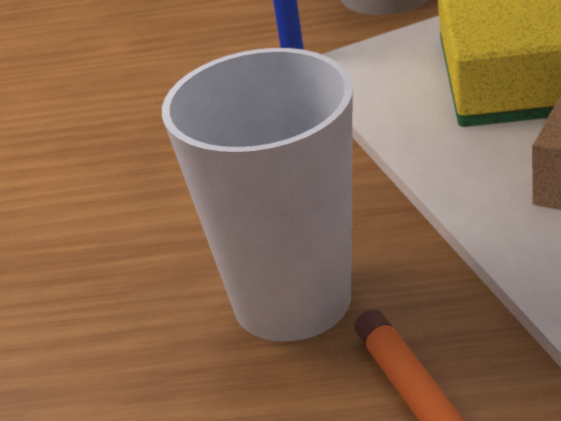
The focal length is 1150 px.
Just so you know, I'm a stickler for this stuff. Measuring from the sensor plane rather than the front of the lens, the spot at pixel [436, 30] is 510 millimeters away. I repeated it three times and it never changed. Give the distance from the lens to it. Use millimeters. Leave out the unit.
510
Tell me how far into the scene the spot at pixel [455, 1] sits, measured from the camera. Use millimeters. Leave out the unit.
463
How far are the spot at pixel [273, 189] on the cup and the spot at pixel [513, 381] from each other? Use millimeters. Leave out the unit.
94
